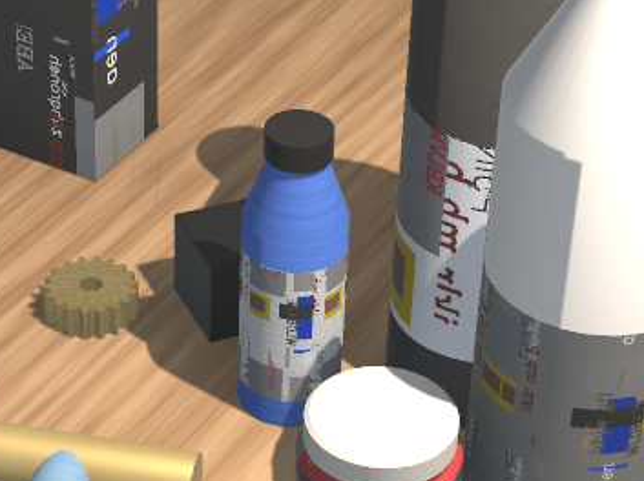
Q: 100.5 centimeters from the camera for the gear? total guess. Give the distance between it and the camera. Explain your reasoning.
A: Actual size ~ 4.3 cm
Opposite edges: (44, 298), (137, 298)
Apparent size = 137 - 44 = 93 px
Focal length ~ 2240 px
Distance from the camera = focal length * actual size / apparent size = 2240 * 4.3 / 93 = 103.6 cm
